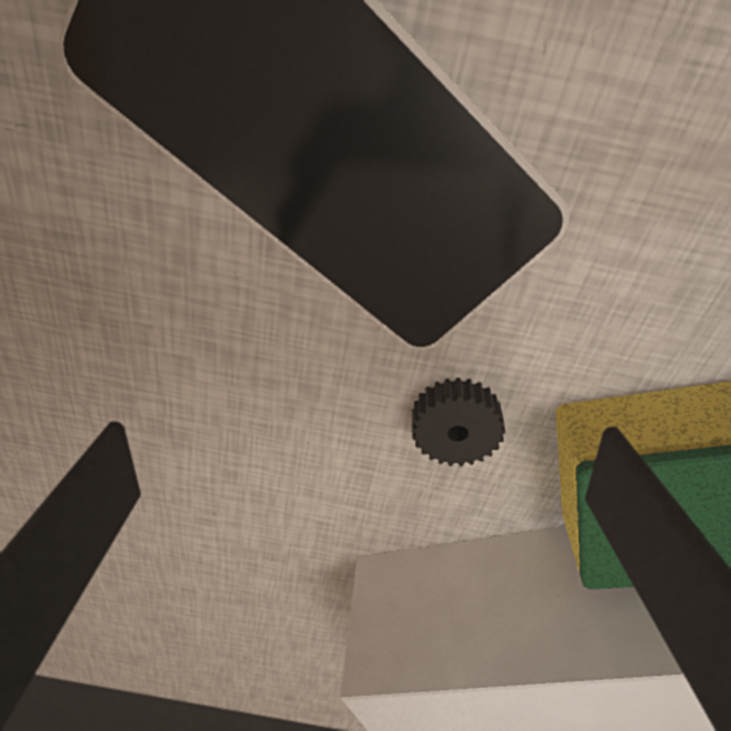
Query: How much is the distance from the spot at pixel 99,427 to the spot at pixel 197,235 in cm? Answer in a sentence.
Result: Taking depth into account, the spot at pixel 99,427 and the spot at pixel 197,235 are 11.2 cm apart.
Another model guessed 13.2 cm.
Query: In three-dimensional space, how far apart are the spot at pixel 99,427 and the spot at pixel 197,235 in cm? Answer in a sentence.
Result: Going straight from the spot at pixel 99,427 to the spot at pixel 197,235 covers 11.2 cm.
